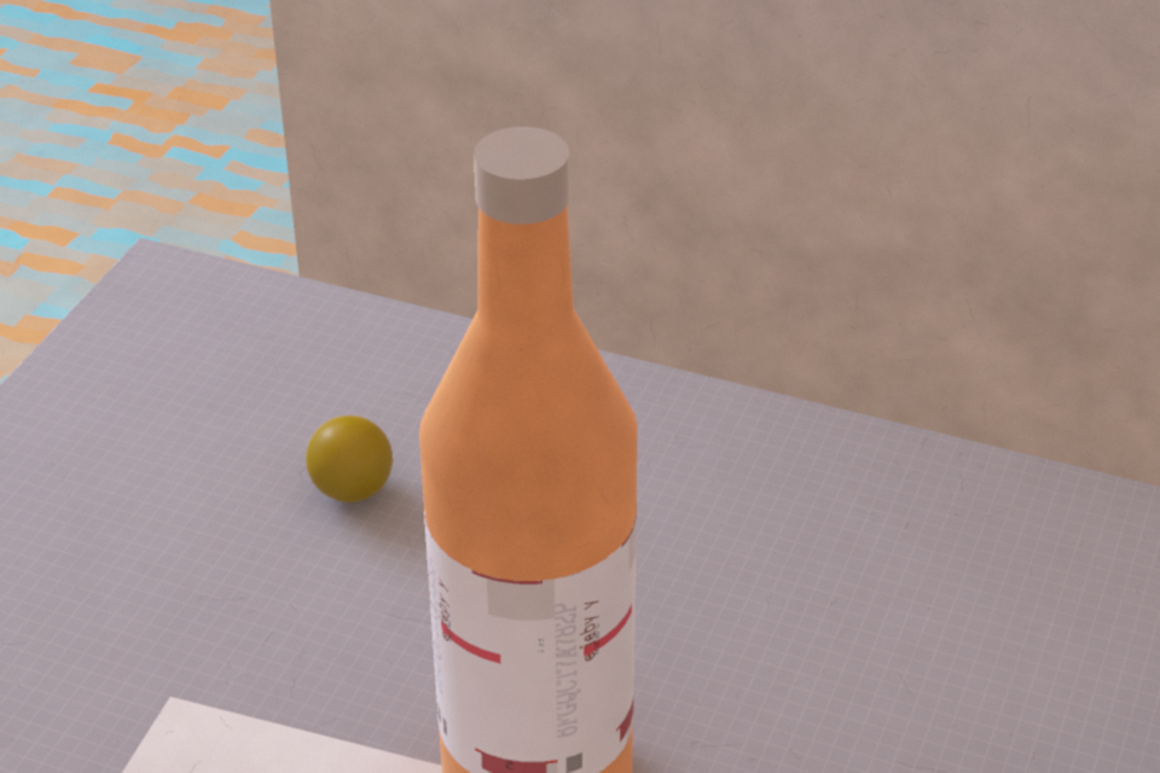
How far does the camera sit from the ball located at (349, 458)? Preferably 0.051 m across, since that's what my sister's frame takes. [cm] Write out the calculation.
Physical size ≈ 3.9 cm
Opposite edges: (306, 458), (392, 458)
Size in the image = 392 − 306 = 86 px
Focal length ≈ 2200 px
Distance from the camera = focal length × physical size ÷ size in the image = 2200 × 3.9 ÷ 86 = 99.8 cm
